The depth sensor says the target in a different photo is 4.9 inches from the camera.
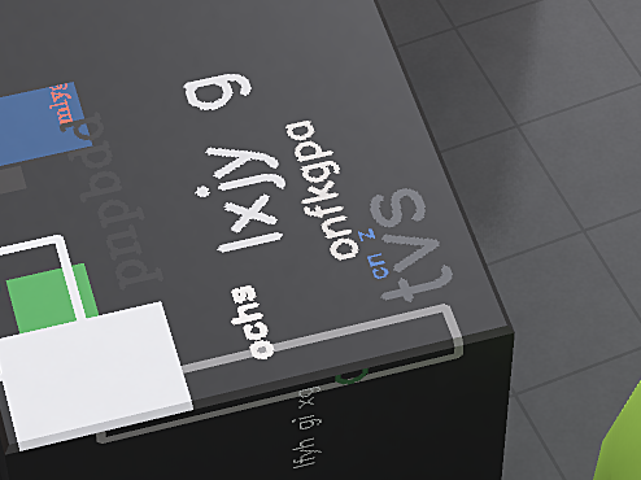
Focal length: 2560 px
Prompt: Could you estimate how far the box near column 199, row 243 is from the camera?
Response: 13.1 inches

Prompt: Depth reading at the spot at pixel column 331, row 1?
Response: 14.2 inches

